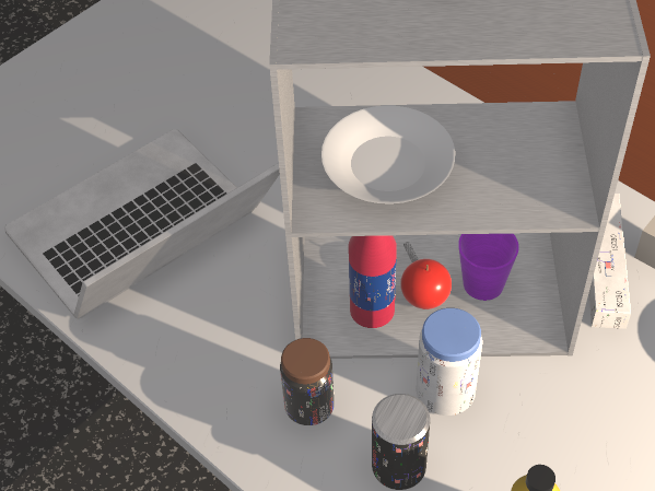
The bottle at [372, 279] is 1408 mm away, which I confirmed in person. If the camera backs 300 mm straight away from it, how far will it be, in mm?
1708
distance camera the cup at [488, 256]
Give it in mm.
1528
